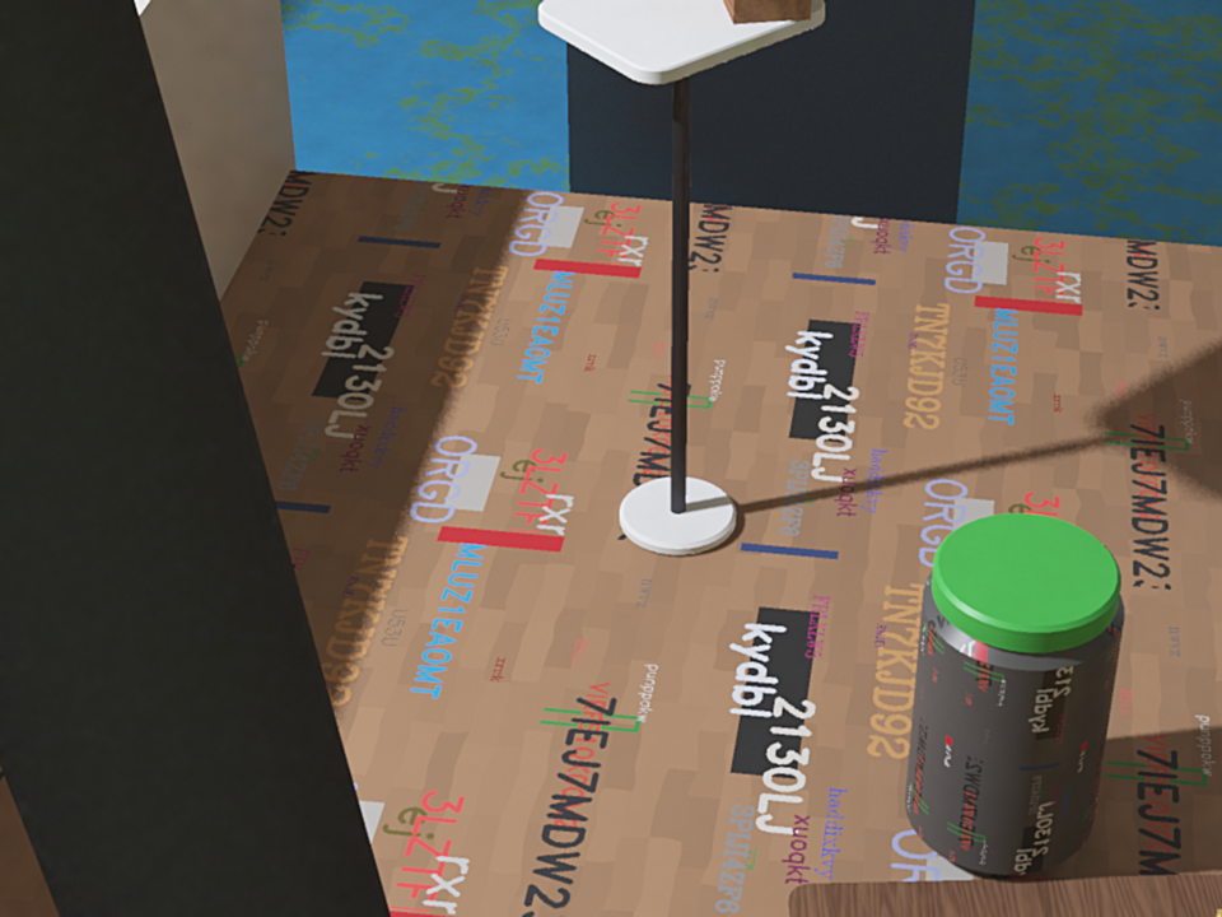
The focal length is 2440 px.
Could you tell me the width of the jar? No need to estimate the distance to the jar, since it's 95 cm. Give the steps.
Distance from the camera = 95.0 cm, as given
Edge pixels: (915, 679), (1110, 707)
Size in pixels = sqrt((1110 - 915)^2 + (707 - 679)^2) = 197 px
Real size = distance from the camera * size in pixels / focal length = 95.0 * 197 / 2440 = 7.7 cm
